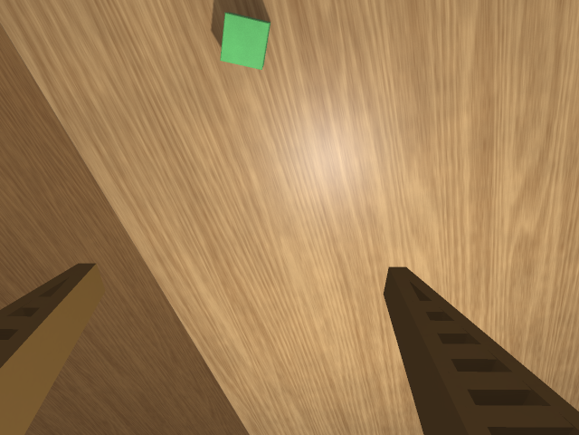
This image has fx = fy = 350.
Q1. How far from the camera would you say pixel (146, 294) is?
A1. roughly 140cm

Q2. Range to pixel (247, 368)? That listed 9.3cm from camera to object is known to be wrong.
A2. roughly 59.8cm

